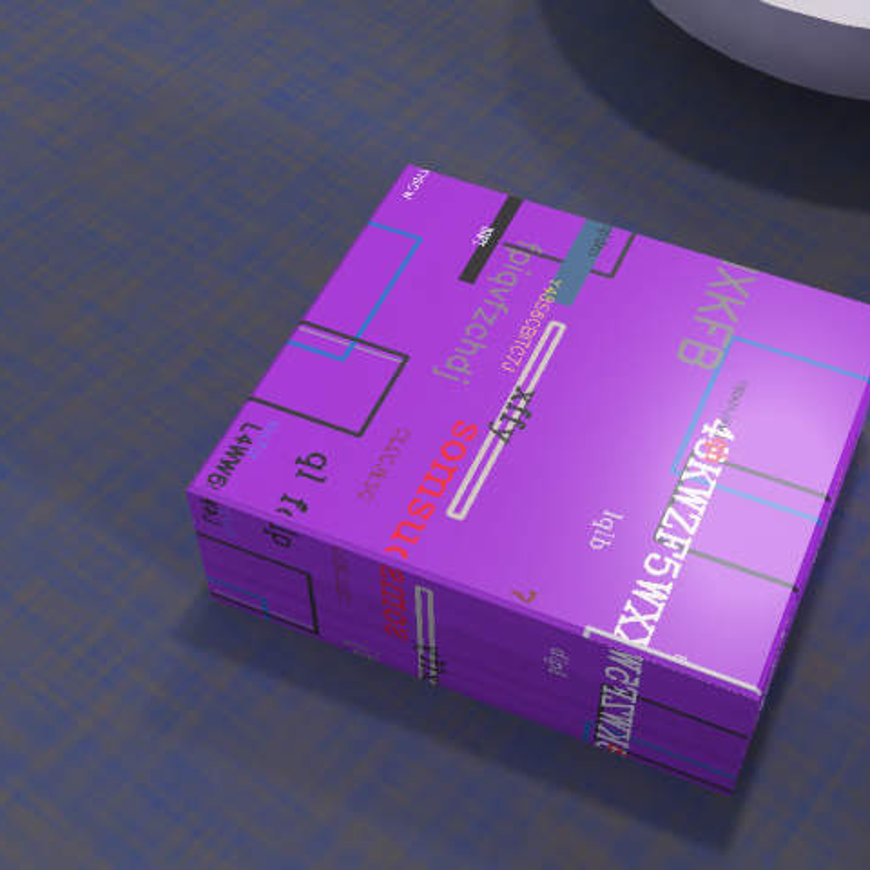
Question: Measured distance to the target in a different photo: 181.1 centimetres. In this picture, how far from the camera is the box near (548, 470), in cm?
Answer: 22.8 centimetres

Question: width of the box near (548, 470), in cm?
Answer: 8.5 centimetres

